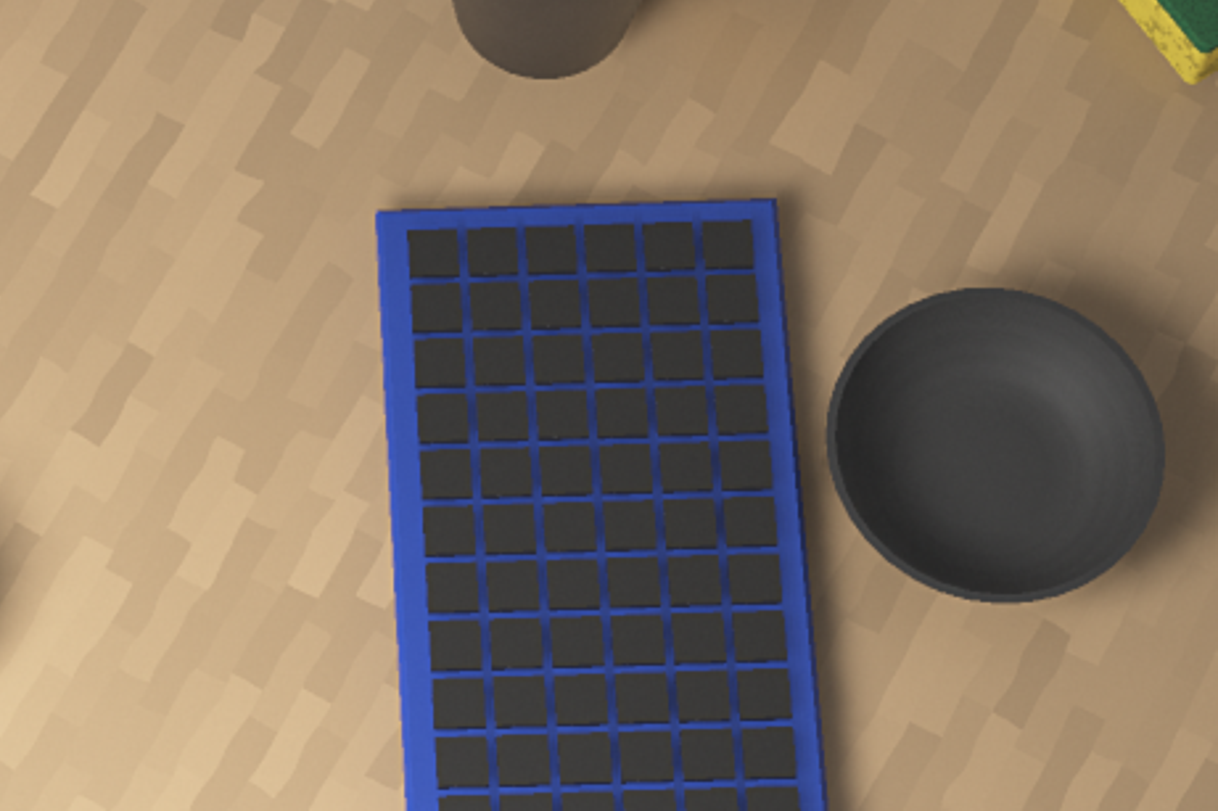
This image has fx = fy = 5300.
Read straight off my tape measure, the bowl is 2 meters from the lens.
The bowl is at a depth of 2 meters.
